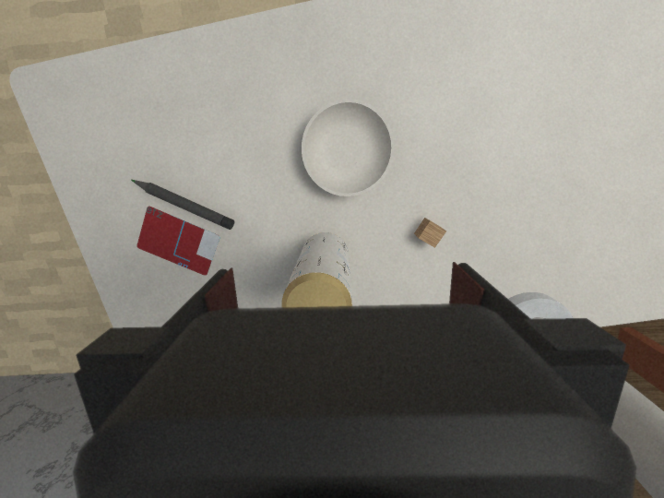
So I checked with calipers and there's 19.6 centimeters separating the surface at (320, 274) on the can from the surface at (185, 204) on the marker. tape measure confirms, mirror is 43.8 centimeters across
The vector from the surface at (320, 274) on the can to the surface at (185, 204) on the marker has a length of 19.6 centimeters.
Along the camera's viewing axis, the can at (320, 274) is 22.5 centimeters out.
